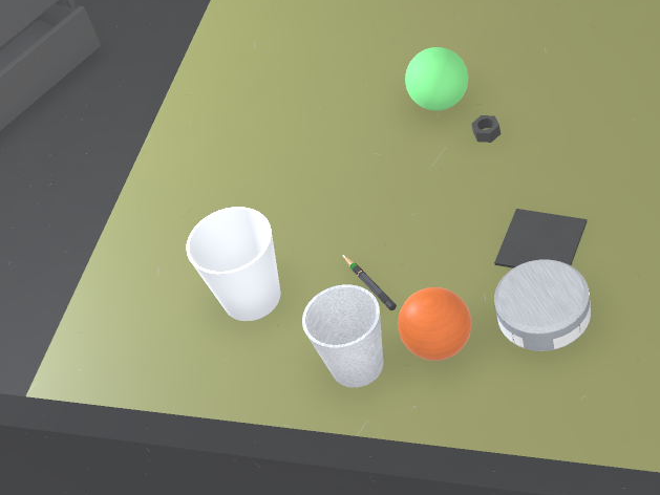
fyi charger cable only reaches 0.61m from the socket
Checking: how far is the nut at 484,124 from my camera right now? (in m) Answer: ~1.45m.
